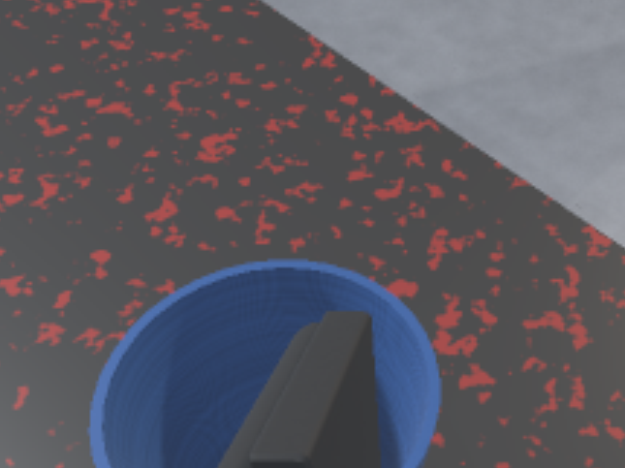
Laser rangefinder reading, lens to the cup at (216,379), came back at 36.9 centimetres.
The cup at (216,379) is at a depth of 36.9 centimetres.
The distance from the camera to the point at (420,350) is 30.9 centimetres.
